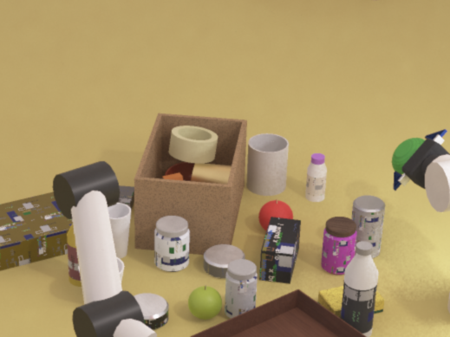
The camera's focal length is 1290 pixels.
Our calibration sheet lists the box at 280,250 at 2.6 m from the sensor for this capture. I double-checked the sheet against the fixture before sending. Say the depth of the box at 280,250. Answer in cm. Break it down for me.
Depth ≈ 260.0 cm (from the question)
So the depth is 260.0 cm.
